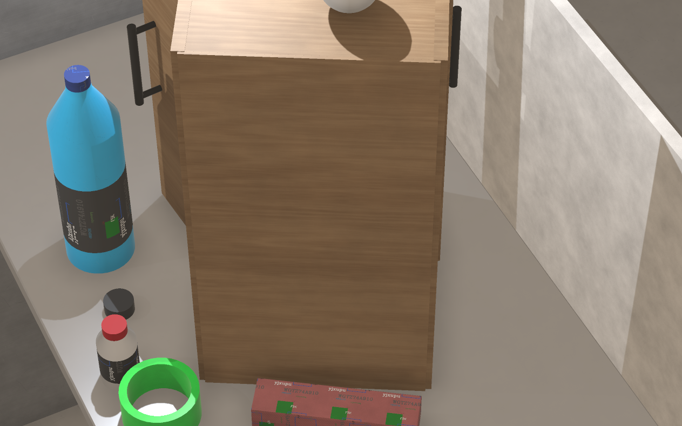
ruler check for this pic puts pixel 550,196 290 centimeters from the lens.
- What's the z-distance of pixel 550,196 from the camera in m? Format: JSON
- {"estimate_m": 2.9}
